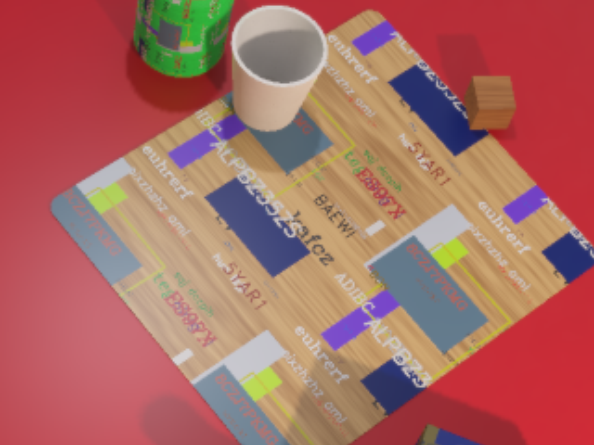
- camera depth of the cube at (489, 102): 1.37 m
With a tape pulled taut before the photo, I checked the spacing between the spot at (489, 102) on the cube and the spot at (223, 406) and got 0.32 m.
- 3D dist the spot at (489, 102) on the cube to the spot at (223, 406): 0.32 m
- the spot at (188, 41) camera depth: 1.34 m
